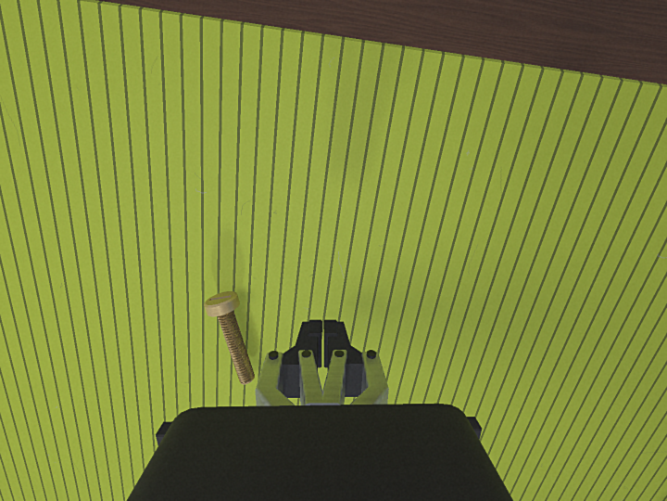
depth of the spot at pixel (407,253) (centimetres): 19.1
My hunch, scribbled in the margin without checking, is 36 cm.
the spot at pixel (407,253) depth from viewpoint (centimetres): 19.1
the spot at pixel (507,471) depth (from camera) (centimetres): 24.8
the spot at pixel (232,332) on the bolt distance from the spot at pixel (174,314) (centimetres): 5.3
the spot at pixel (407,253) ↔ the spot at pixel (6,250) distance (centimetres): 29
